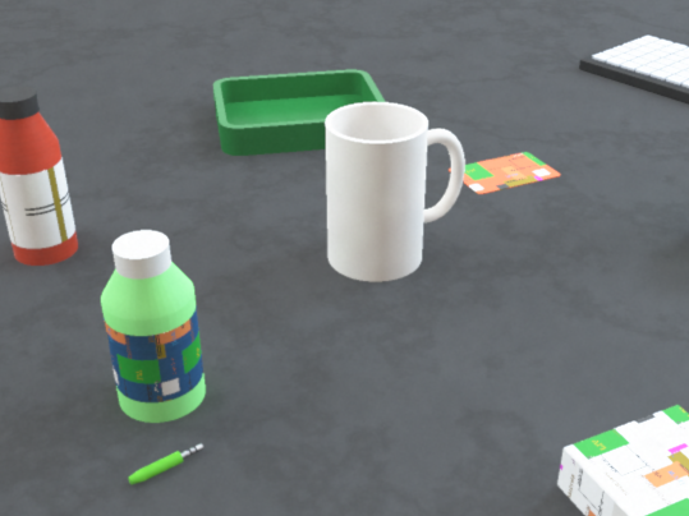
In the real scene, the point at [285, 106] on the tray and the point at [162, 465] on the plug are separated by 517 mm, point to point.
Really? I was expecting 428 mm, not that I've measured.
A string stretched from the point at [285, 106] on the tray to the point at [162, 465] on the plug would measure 517 mm.
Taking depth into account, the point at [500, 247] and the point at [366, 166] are 147 mm apart.
